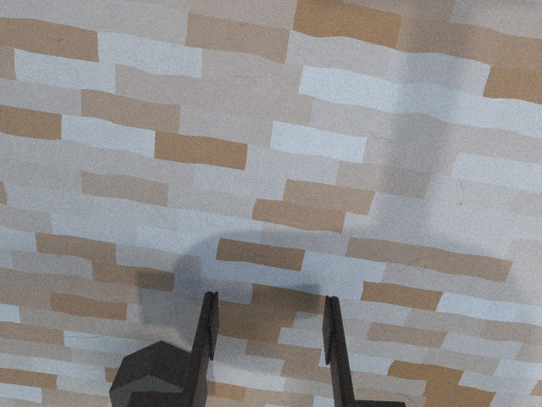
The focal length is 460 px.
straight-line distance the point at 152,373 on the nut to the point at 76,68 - 10 cm
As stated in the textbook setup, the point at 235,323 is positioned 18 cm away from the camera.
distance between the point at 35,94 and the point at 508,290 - 17 cm
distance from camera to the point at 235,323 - 18 cm
